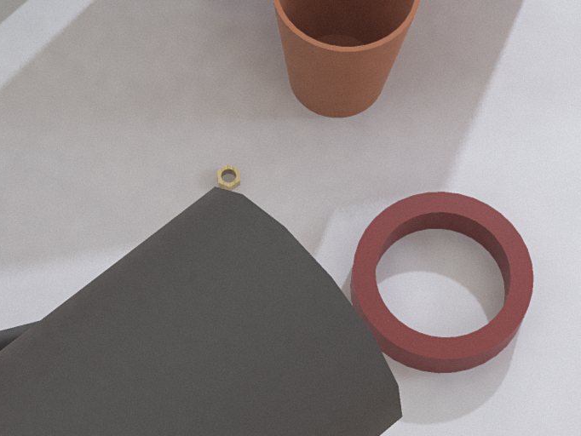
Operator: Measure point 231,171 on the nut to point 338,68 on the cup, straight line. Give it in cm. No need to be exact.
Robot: 10
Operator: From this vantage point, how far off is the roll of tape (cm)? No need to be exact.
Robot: 100
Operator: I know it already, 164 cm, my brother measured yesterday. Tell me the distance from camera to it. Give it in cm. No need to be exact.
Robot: 164
